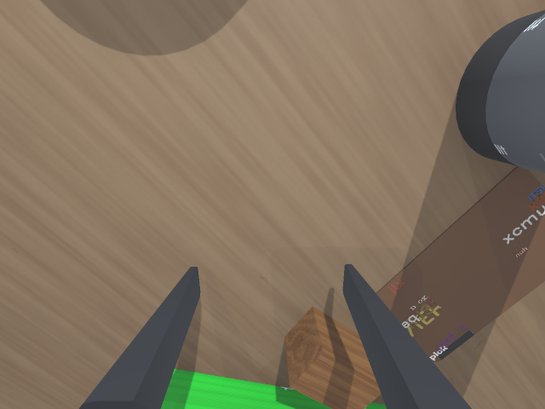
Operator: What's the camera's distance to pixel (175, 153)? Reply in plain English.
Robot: The z-distance from the camera to pixel (175, 153) is 10.5 cm.
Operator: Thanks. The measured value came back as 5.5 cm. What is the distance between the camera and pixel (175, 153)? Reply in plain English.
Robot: The distance between the lens and pixel (175, 153) is 5.5 cm.
